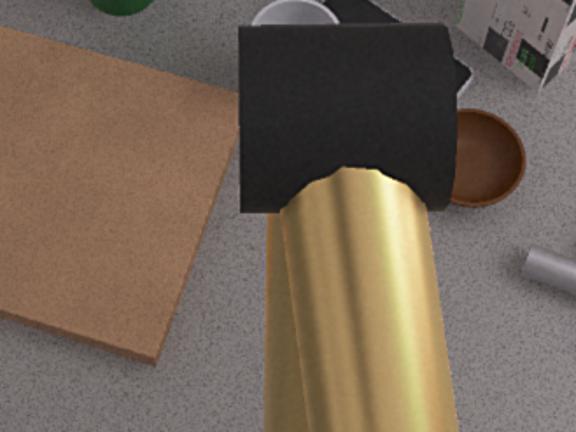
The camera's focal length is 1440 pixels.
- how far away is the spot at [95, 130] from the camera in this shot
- 1137 mm
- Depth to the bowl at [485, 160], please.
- 1157 mm
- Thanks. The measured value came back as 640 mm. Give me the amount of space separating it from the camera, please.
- 640 mm
